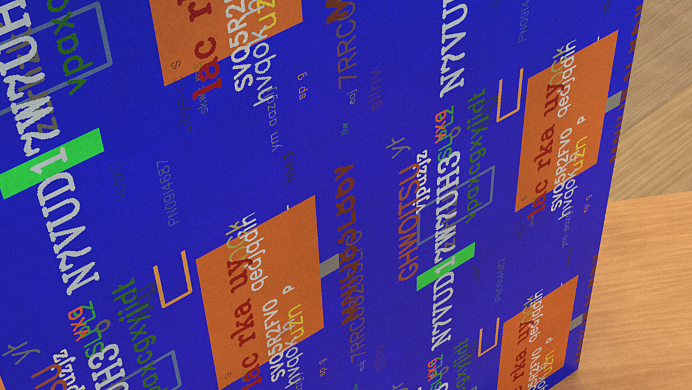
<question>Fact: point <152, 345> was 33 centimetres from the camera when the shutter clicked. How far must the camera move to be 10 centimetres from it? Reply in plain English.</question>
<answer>Going by the figure you gave, it's 23 centimetres.</answer>
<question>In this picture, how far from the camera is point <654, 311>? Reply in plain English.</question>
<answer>54.6 centimetres from the camera.</answer>
